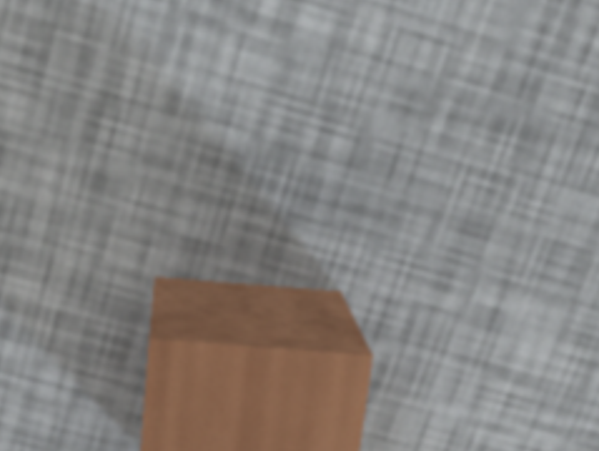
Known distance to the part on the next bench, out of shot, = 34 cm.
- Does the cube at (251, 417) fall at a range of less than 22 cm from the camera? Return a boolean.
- True
